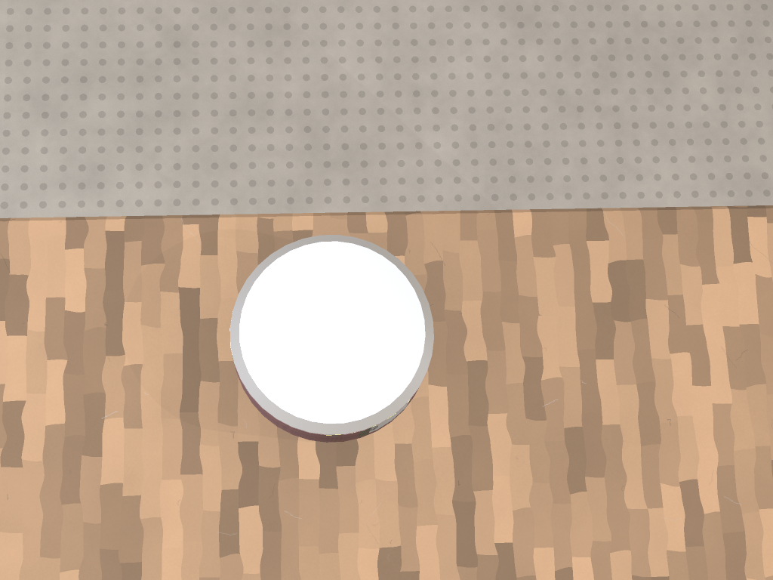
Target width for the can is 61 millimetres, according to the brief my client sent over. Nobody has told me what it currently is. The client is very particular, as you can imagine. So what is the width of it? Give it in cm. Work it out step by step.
Distance ≈ 54.3 cm
Edges: (239, 292), (420, 383)
Span in pixels = √((420 − 239)² + (383 − 292)²) = 203 px
Focal length ≈ 1310 px
Actual span = distance × span in pixels / focal length = 54.3 × 203 / 1310 = 8.4 cm
